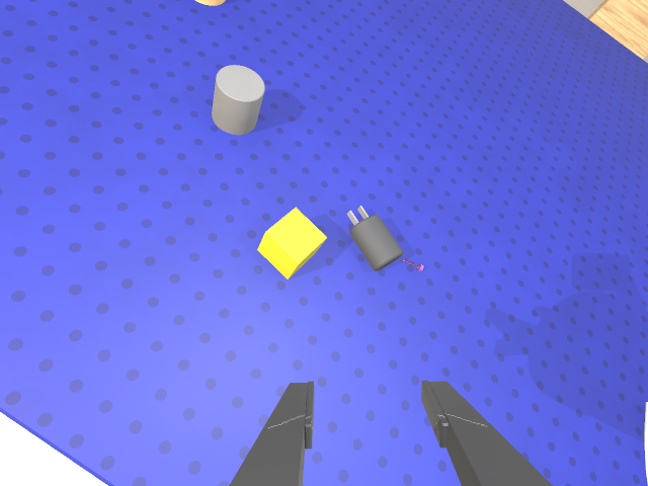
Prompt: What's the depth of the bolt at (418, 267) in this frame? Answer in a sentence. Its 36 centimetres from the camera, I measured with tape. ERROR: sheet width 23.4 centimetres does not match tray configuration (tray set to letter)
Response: The distance between the lens and the bolt at (418, 267) is 36 centimetres.

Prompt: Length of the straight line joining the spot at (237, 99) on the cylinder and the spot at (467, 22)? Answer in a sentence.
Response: A string stretched from the spot at (237, 99) on the cylinder to the spot at (467, 22) would measure 45.5 centimetres.

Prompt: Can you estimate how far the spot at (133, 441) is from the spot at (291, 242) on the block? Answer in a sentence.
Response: Measured point to point, the spot at (291, 242) on the block and the spot at (133, 441) are 16.1 centimetres apart.

